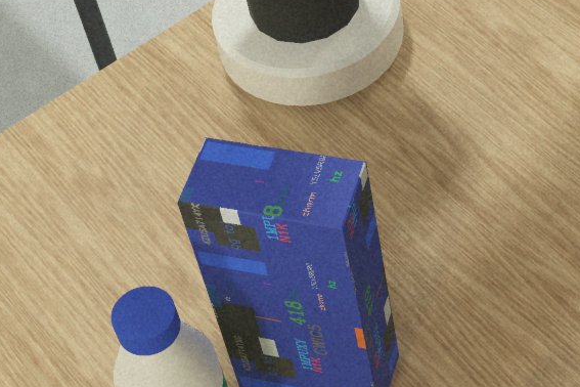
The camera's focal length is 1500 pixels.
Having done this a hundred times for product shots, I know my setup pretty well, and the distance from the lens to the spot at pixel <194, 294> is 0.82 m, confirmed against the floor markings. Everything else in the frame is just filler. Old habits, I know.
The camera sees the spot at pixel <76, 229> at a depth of 0.86 m.
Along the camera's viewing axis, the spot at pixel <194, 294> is 0.82 m out.
